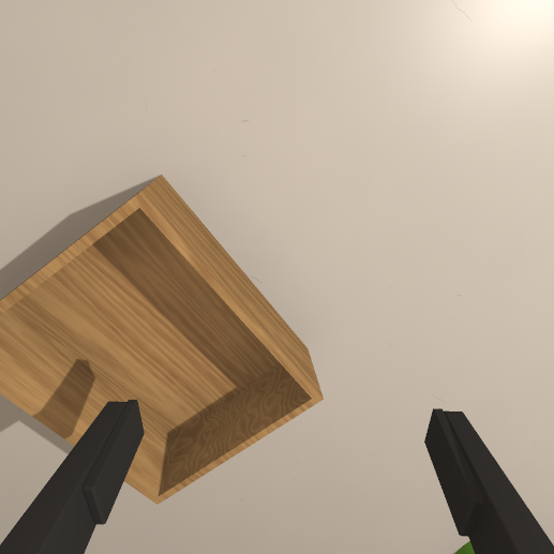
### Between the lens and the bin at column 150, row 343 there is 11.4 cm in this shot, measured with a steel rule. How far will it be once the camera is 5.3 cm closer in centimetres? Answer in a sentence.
Going by the figure you gave, it's 6.1 cm.

